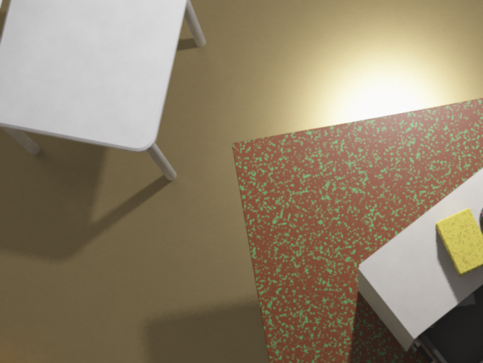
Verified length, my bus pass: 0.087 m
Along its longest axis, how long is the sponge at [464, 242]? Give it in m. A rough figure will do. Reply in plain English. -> Roughly 0.1 m.
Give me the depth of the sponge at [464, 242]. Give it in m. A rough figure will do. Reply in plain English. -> The depth is 2.6 m.
